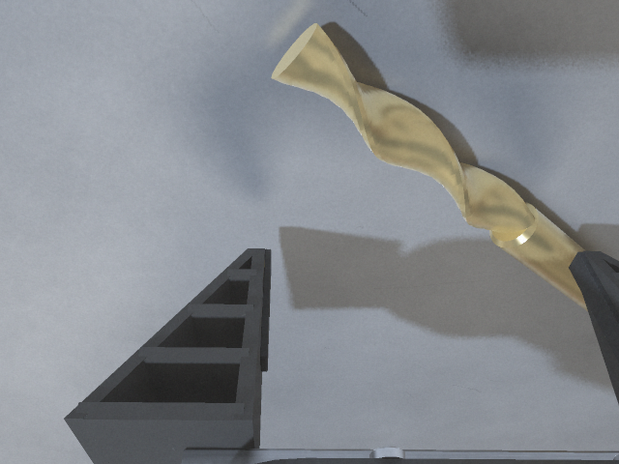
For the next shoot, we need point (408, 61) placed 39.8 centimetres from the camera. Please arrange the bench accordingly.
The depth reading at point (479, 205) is 11 centimetres.
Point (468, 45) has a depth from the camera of 9.4 centimetres.
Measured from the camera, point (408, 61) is 9.5 centimetres away.
